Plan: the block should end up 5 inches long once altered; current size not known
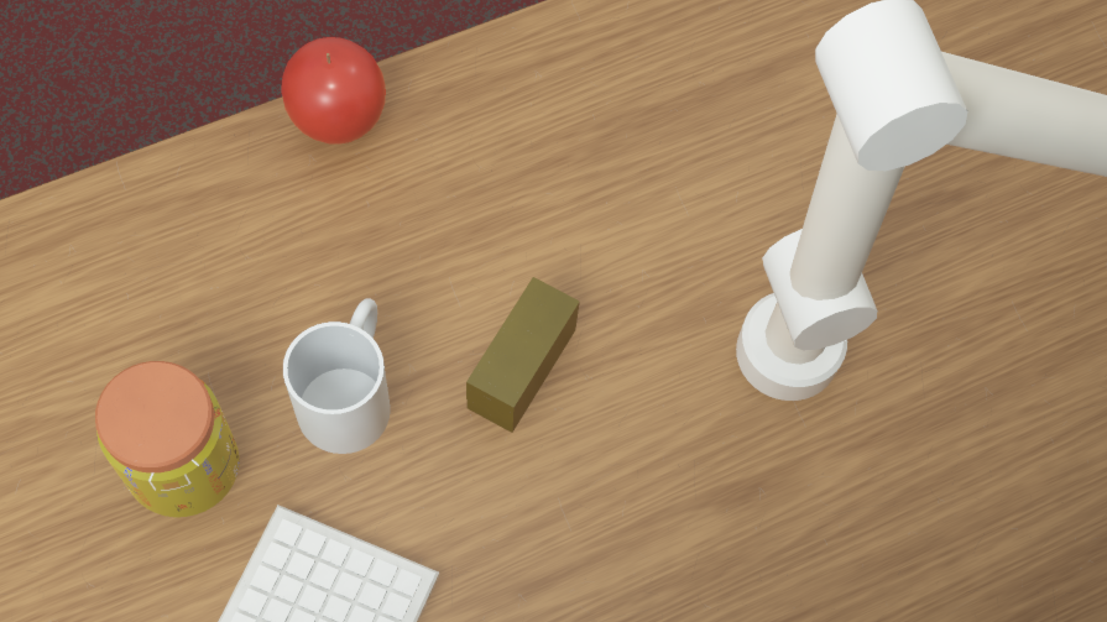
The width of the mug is 3 inches.
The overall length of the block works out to 4 inches.
